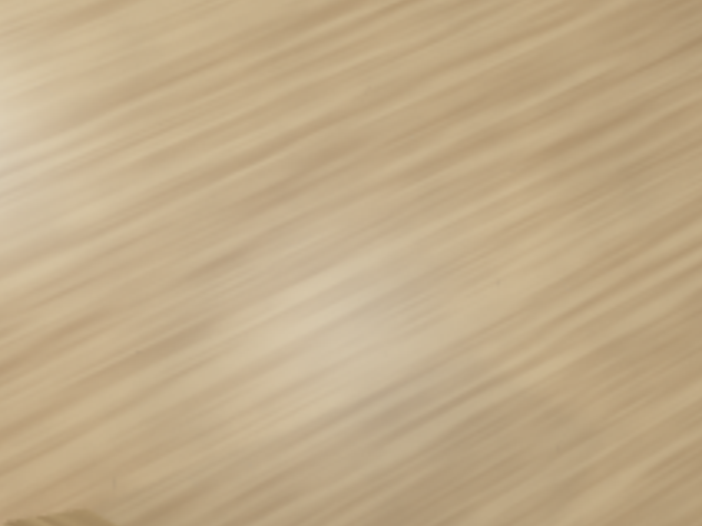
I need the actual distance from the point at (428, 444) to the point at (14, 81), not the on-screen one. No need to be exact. 20 centimeters.
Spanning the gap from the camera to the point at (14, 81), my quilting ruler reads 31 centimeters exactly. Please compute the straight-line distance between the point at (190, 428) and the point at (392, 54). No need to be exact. 16 centimeters.
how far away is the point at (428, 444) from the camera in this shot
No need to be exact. 27 centimeters.
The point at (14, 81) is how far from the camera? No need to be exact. 31 centimeters.
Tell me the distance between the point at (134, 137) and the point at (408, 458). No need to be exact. 16 centimeters.
